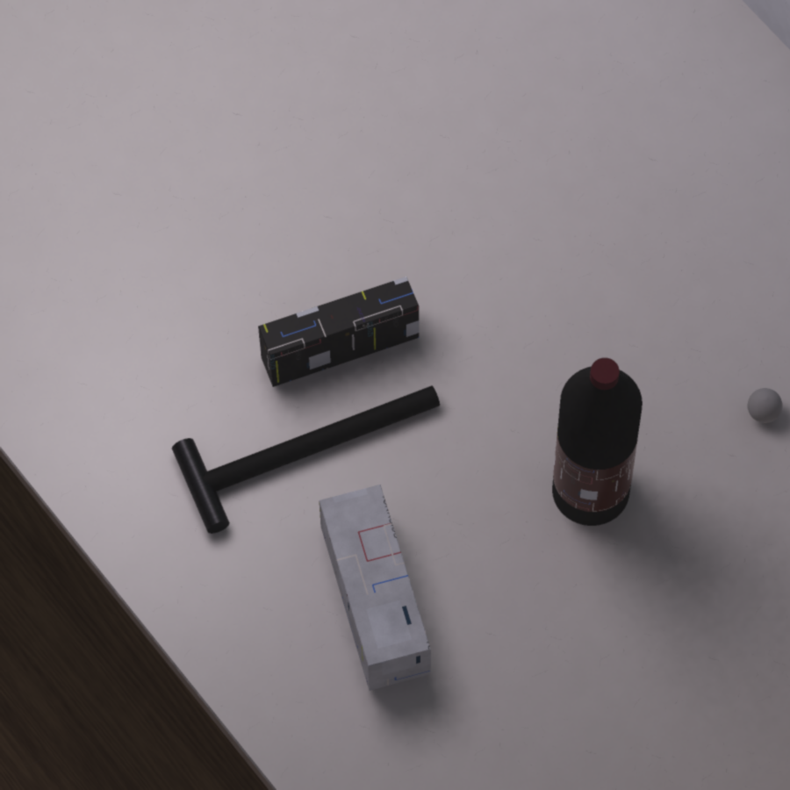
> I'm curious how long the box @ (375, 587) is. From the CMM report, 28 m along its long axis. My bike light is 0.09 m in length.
Roughly 0.22 m. The 28 m figure must have the wrong number or unit.
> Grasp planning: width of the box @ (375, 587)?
0.08 m.
